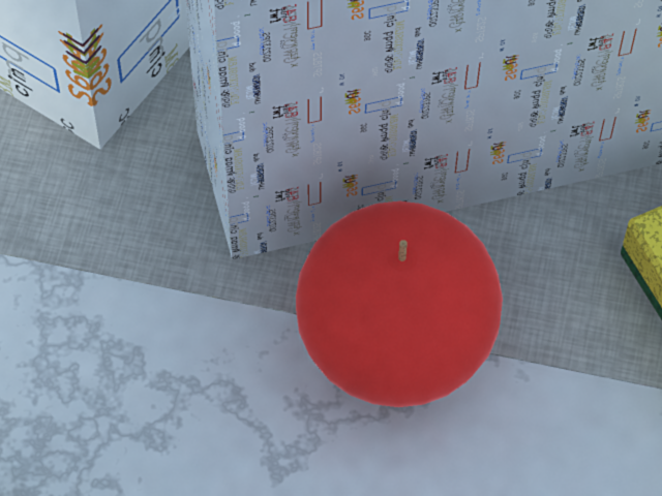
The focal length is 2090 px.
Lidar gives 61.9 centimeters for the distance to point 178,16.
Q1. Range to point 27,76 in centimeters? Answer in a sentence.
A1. The distance between the lens and point 27,76 is 61.2 centimeters.

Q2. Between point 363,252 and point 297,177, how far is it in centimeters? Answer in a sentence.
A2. In the real scene, point 297,177 and point 363,252 are separated by 3.7 centimeters, point to point.

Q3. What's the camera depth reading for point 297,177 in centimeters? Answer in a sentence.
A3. Along the camera's viewing axis, point 297,177 is 57.2 centimeters out.

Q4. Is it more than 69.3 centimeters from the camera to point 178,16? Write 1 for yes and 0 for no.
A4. 0

